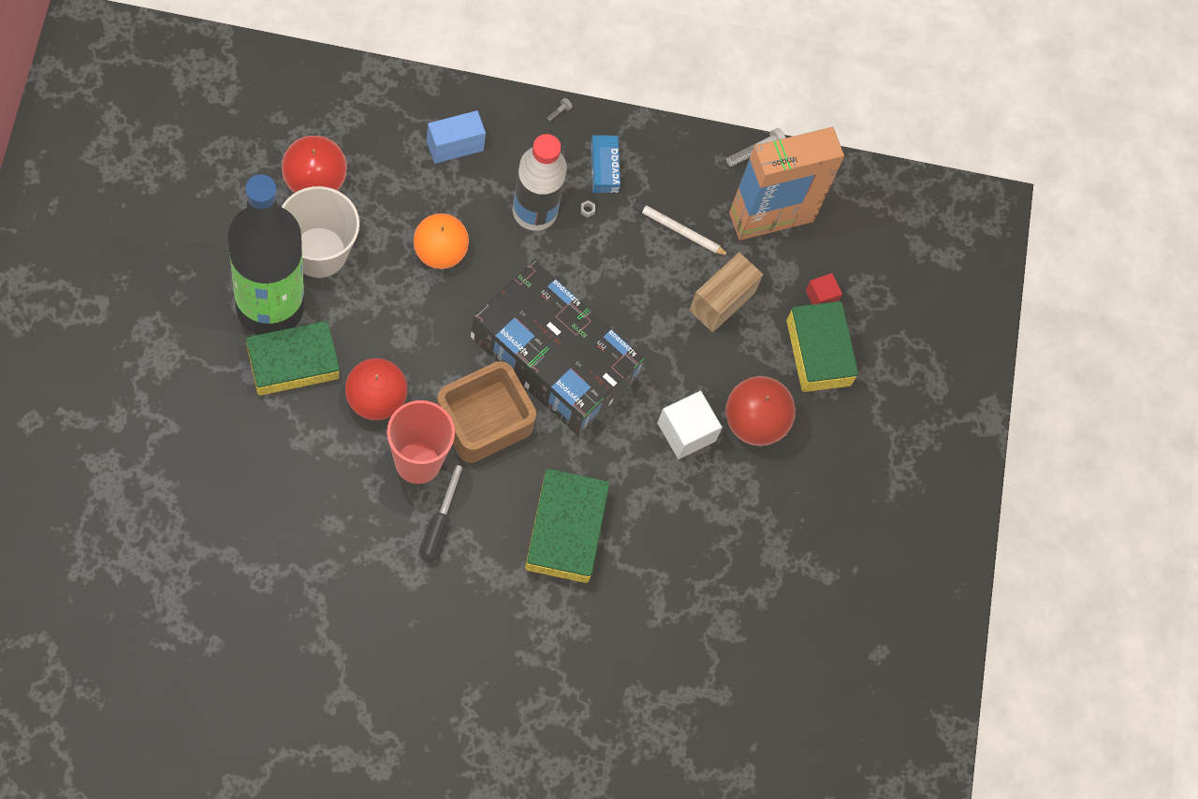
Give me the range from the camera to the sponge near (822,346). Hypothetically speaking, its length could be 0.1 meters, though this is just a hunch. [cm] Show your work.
Actual span ≈ 9.8 cm
Opposite edges: (813, 304), (831, 387)
Span in the image = √((831 − 813)² + (387 − 304)²) = 85 px
Focal length ≈ 2210 px
Depth = focal length × actual span ÷ span in the image = 2210 × 9.8 ÷ 85 = 254.8 cm
